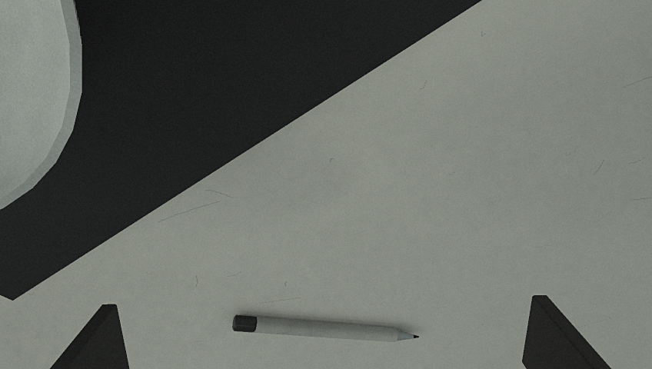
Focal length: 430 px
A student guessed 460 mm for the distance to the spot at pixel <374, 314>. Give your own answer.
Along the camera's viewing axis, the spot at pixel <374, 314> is 307 mm out.
